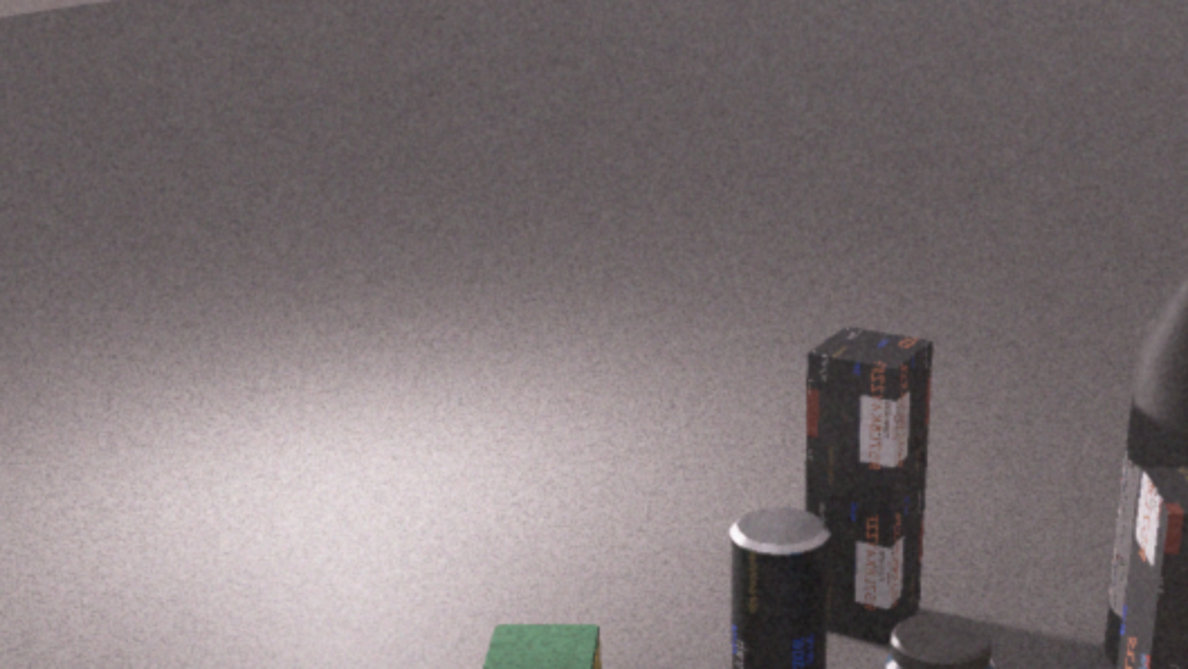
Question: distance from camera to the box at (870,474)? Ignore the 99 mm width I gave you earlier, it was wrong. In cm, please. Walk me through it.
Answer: True size ≈ 8.4 cm
Edge pixels: (807, 483), (924, 488)
Size in the image = √((924 − 807)² + (488 − 483)²) = 117 px
Focal length ≈ 1630 px
Distance from the camera = focal length × true size ÷ size in the image = 1630 × 8.4 ÷ 117 = 117.0 cm
